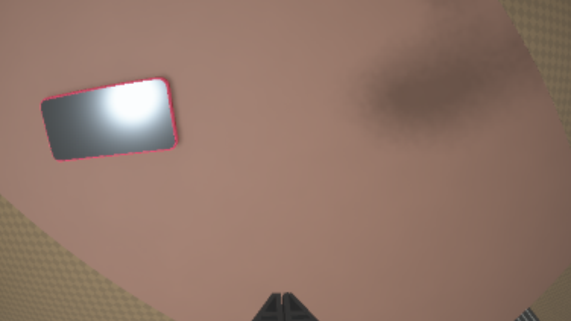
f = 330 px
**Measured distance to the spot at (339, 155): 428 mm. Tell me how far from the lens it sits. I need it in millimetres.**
428 millimetres

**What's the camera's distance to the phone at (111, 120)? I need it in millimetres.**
about 370 millimetres

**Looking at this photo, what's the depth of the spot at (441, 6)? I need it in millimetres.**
about 366 millimetres

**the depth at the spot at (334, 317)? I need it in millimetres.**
about 544 millimetres

